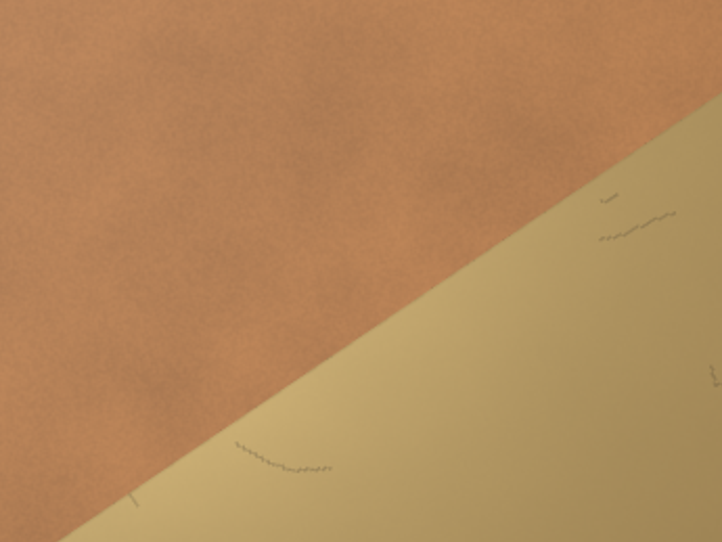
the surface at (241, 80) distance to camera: 169 millimeters
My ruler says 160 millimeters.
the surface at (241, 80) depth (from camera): 160 millimeters
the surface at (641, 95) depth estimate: 157 millimeters
